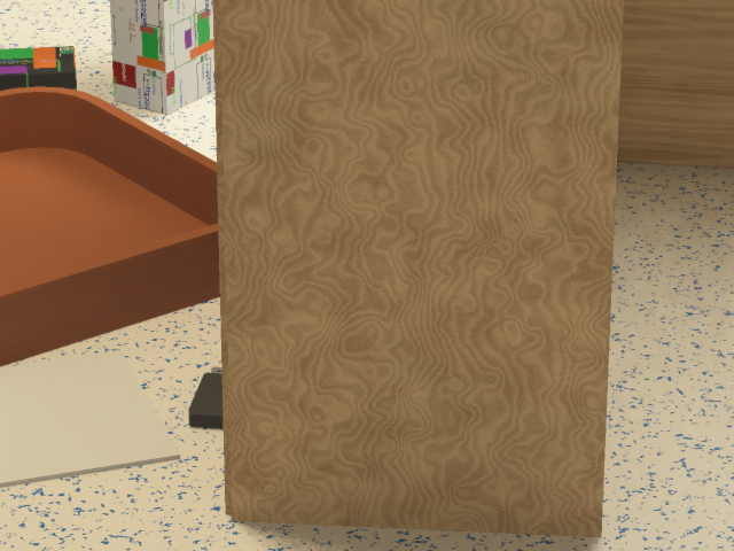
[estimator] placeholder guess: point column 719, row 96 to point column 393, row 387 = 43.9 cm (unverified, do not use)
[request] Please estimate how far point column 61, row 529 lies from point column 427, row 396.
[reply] around 16.6 cm
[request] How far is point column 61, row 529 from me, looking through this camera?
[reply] around 118.4 cm
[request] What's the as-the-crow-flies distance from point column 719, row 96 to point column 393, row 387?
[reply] around 42.1 cm
